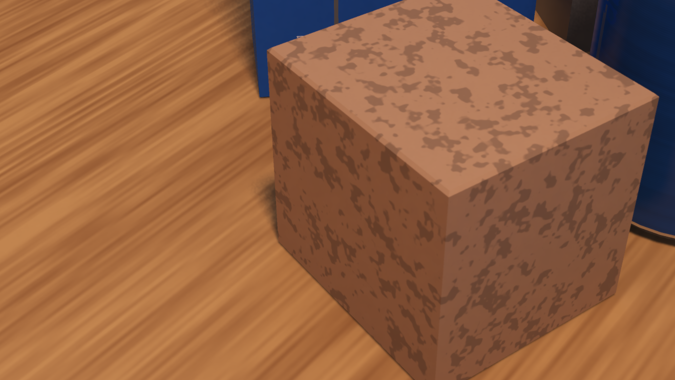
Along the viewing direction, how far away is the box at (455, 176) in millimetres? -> 209
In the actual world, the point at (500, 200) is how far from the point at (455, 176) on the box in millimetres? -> 14
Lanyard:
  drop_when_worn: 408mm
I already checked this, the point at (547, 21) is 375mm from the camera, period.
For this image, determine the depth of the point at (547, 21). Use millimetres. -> 375
